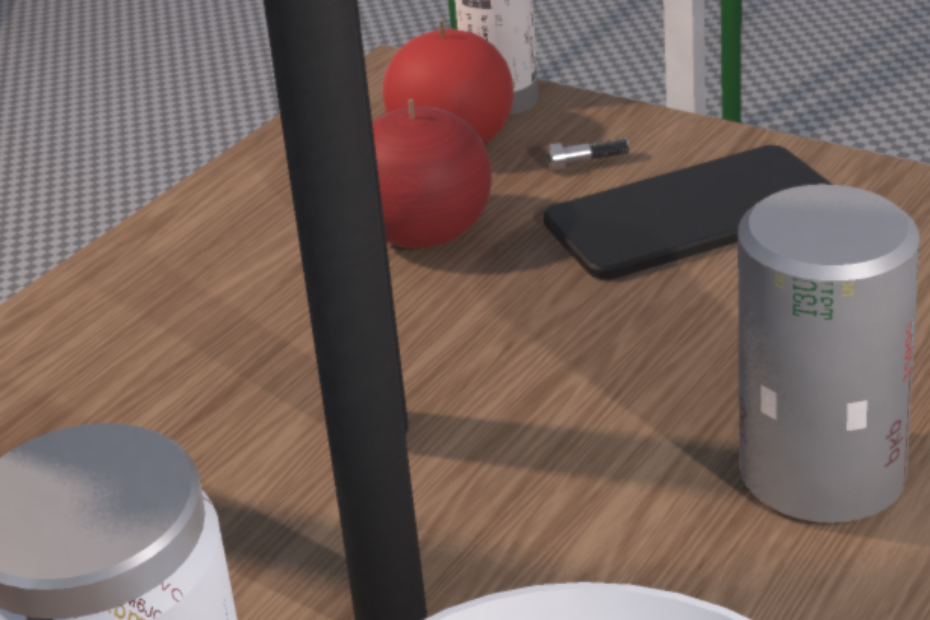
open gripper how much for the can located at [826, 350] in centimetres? Around 6.3 centimeters.
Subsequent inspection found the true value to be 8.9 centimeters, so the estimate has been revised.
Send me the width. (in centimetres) 8.9 centimeters.
